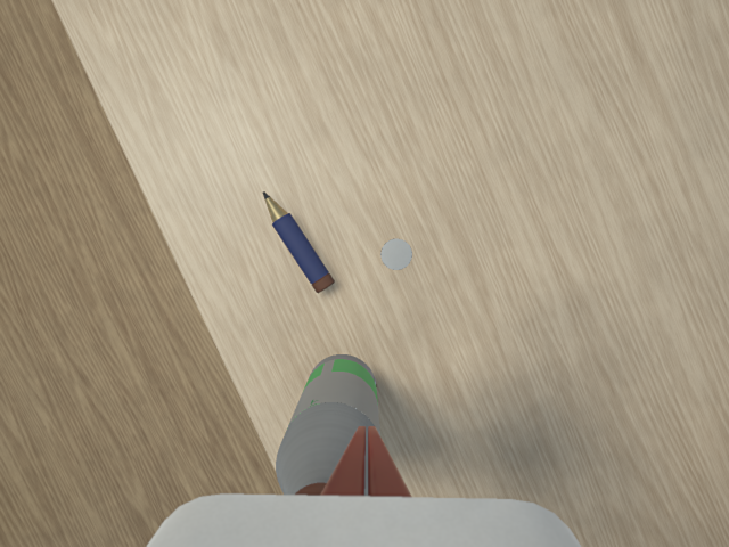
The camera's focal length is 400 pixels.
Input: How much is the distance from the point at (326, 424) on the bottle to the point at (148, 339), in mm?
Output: 1279 millimetres
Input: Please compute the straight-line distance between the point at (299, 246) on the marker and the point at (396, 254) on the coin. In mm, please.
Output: 77 millimetres
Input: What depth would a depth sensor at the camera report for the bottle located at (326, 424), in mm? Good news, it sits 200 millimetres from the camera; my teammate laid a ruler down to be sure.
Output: 200 millimetres
